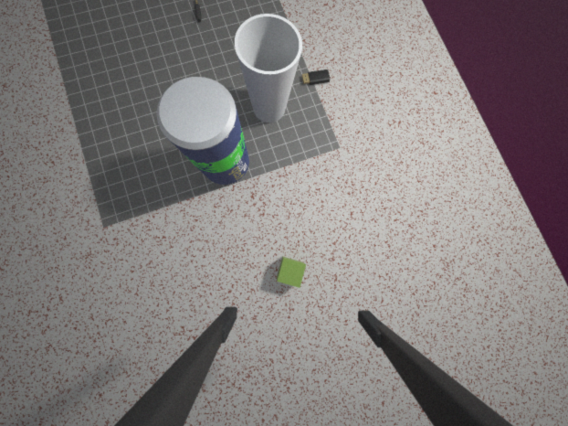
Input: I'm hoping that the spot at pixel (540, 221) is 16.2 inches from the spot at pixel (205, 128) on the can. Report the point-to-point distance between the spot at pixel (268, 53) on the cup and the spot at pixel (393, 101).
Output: 7.8 inches
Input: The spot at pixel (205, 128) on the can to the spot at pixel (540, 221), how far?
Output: 76.6 inches
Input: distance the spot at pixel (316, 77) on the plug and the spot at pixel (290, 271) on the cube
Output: 11 inches
